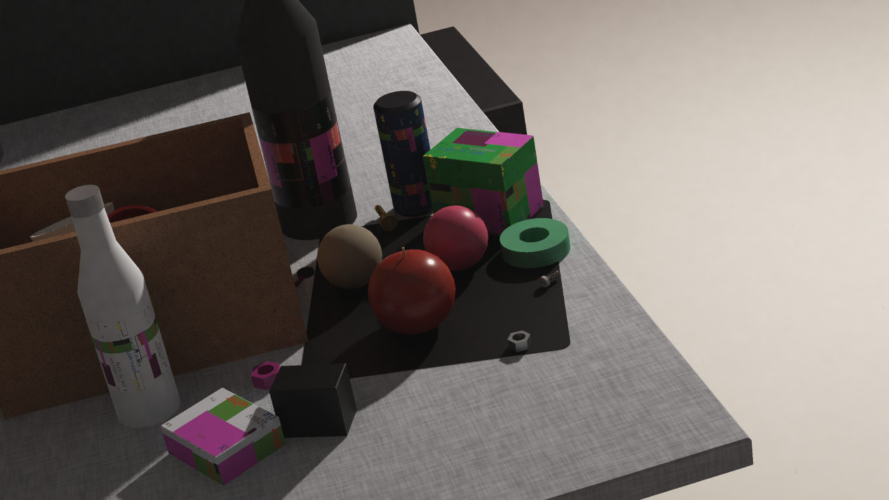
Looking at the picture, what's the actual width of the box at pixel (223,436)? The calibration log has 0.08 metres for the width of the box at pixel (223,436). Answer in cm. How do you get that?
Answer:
Real size = 8.0 cm (from the question)
So the width is 8.0 cm.
